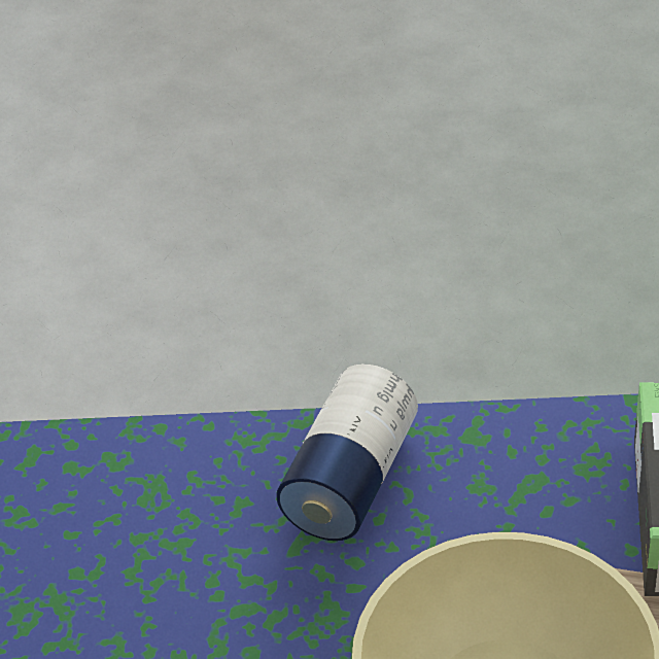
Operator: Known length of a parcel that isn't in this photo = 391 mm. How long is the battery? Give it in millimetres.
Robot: 69 mm
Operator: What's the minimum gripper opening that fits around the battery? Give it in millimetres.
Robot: 32 mm
